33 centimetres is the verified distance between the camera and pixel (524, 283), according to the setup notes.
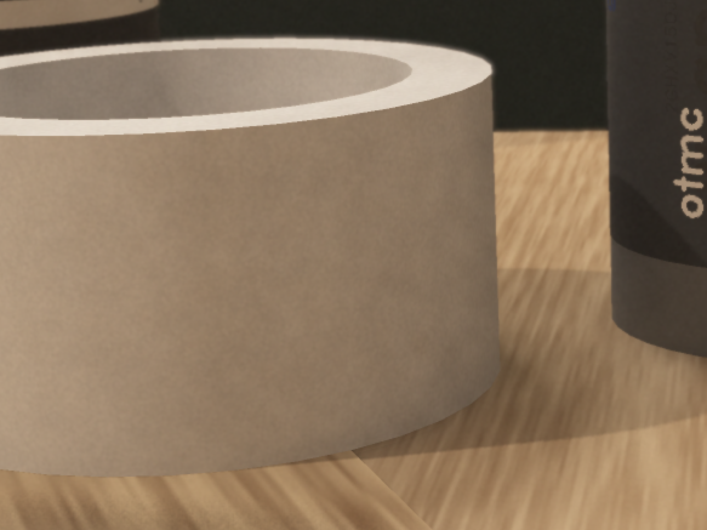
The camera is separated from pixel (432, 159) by 25.2 centimetres.
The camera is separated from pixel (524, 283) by 33 centimetres.
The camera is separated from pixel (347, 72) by 30.1 centimetres.
